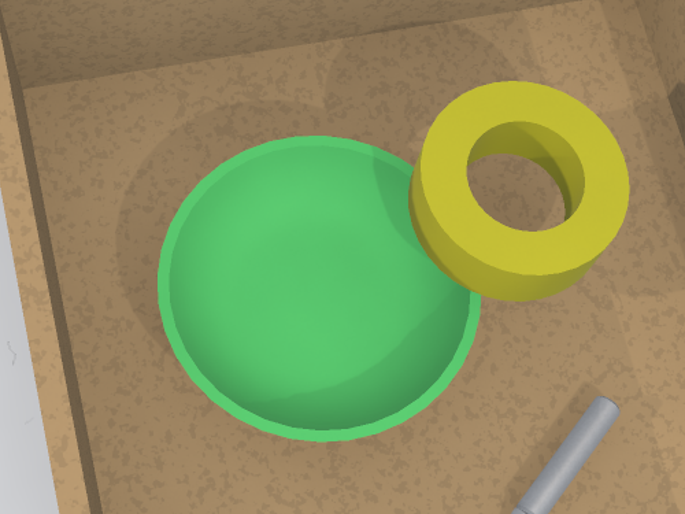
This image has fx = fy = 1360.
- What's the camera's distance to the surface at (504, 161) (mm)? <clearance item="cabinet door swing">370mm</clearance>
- About 399mm
